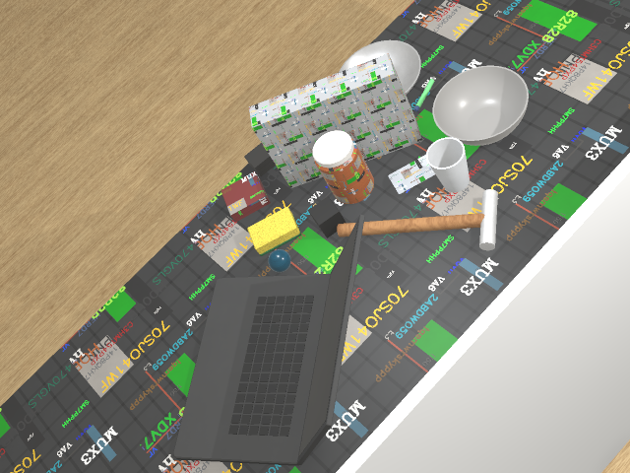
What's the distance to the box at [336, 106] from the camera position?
Depth: 1.61 metres.
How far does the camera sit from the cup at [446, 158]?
1.62 metres or so.
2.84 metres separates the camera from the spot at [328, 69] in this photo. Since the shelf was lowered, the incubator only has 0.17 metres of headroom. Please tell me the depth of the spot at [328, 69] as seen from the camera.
2.84 metres, going by the figure you gave.
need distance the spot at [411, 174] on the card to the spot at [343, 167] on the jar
I get 0.15 metres.
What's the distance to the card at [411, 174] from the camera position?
It's 1.68 metres away.
